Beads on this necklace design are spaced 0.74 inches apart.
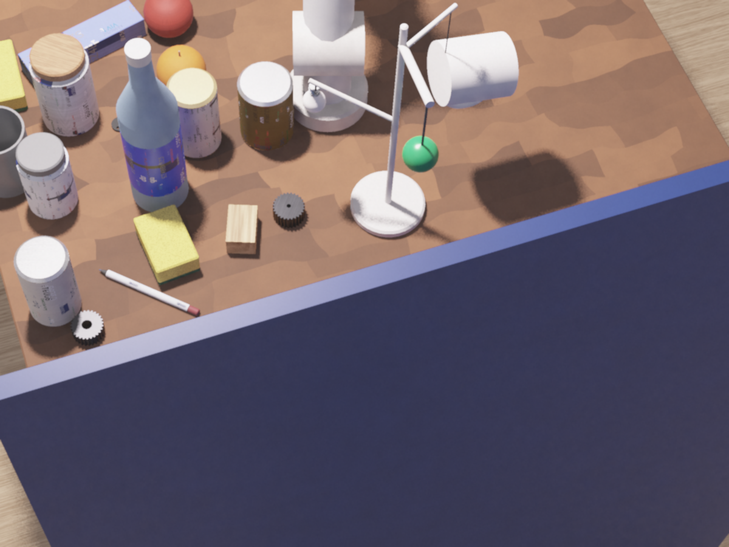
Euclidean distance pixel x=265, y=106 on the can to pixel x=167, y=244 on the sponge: 9 inches
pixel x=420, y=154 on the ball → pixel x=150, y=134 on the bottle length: 14 inches
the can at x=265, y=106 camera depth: 74 inches
